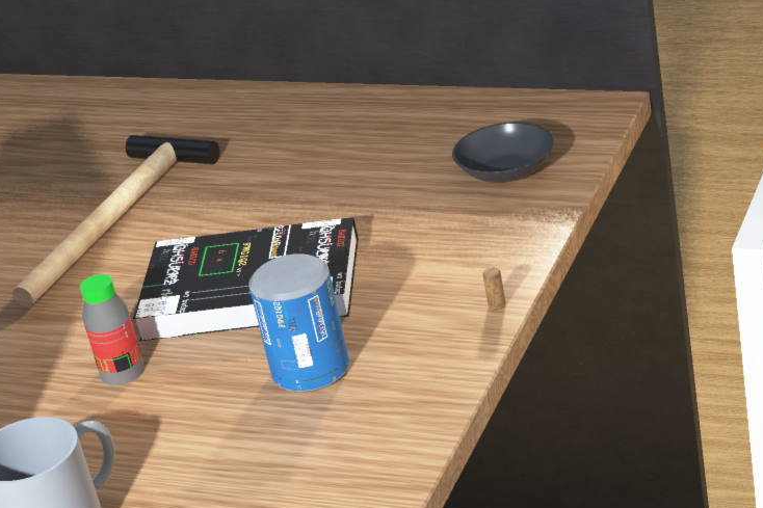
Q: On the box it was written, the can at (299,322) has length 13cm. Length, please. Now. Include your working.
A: Actual size ≈ 13.0 cm (given)
No estimate is needed, so the answer is 13.0 cm.
